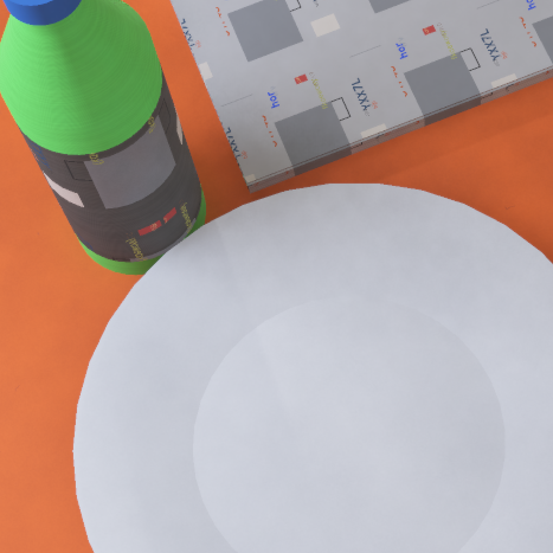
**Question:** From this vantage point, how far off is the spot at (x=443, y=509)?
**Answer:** Approximately 673 millimeters.

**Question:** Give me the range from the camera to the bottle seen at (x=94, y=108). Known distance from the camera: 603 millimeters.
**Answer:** 603 millimeters.

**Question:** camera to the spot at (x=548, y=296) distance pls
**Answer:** Approximately 694 millimeters.

